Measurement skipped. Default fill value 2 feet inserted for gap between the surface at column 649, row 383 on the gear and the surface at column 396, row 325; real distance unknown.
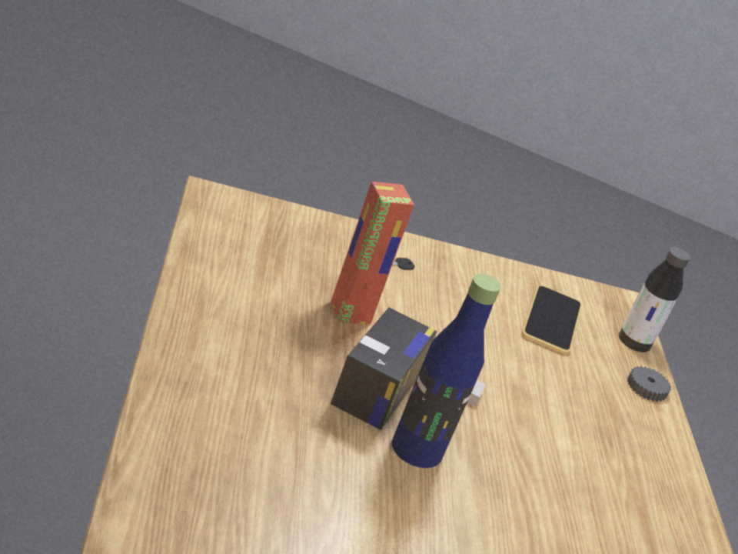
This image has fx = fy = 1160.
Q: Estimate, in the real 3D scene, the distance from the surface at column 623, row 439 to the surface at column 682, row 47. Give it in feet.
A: approximately 9 feet
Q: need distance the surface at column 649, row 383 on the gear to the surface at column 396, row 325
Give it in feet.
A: approximately 1.3 feet
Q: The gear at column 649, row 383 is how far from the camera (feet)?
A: approximately 5 feet
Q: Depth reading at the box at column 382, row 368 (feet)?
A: approximately 4.2 feet
